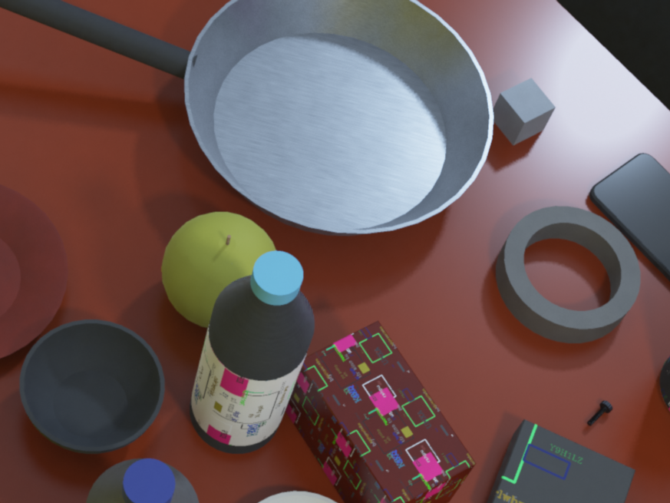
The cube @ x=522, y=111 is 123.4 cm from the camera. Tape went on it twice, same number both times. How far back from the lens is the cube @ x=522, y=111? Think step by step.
Depth ≈ 123.4 cm (as stated)
There's nothing to calculate: the depth is 123.4 cm.
